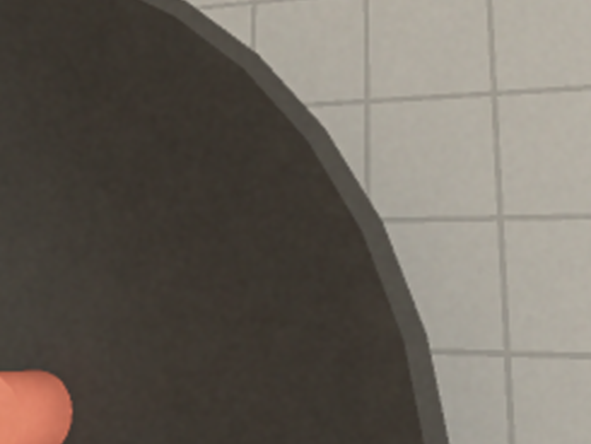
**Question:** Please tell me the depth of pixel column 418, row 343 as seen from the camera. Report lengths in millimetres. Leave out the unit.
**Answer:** 94

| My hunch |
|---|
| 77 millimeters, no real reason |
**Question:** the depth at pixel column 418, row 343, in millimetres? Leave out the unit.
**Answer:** 94

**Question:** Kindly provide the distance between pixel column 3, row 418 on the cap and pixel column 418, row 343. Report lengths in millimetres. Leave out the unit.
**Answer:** 77

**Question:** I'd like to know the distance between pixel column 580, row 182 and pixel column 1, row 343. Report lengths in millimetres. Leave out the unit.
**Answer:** 119

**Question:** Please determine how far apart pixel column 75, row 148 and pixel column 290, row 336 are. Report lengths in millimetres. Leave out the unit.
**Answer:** 59

